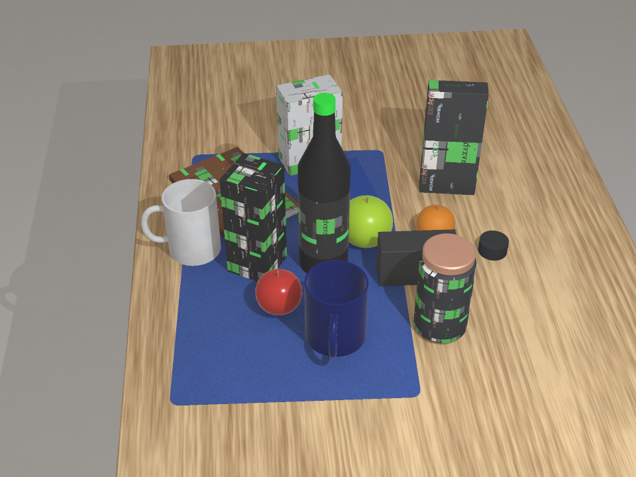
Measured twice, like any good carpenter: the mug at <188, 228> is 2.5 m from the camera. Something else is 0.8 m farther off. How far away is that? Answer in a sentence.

It works out to 3.3 m.

